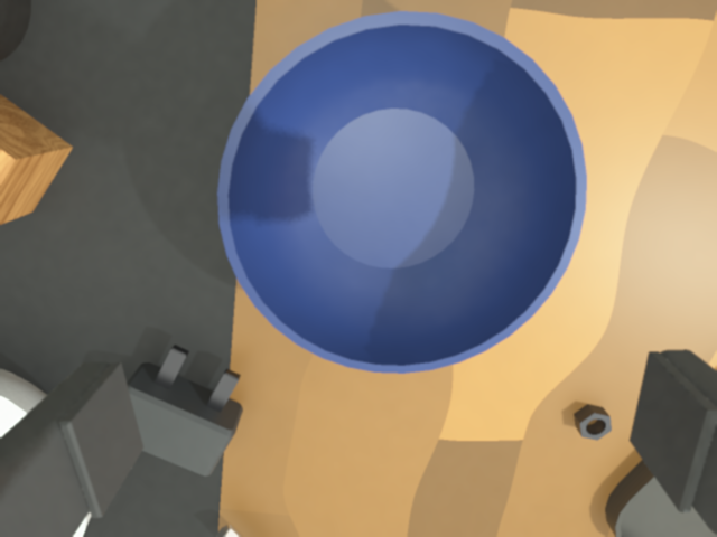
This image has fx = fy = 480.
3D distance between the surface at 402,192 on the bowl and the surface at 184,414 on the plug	11.8 centimeters.
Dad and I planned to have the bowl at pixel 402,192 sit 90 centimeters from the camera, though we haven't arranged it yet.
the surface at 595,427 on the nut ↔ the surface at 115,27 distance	24 centimeters.
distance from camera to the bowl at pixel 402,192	17 centimeters.
